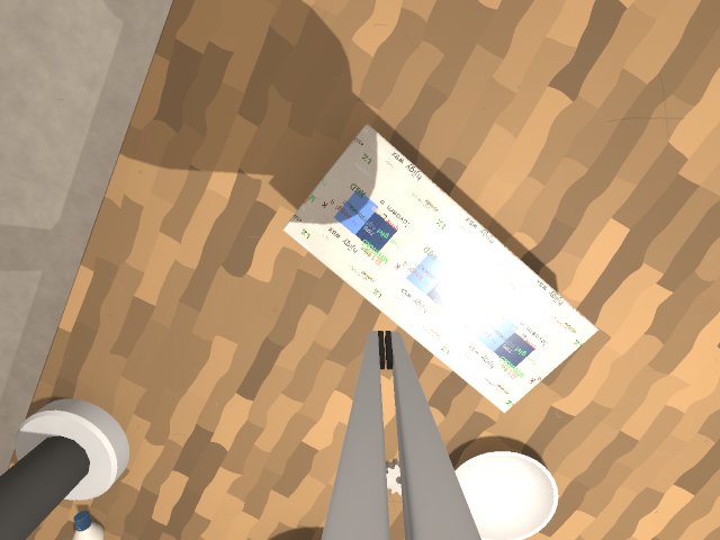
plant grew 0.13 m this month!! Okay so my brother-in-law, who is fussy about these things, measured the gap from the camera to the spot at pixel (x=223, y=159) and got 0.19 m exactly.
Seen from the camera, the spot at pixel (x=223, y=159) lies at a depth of 0.19 m.
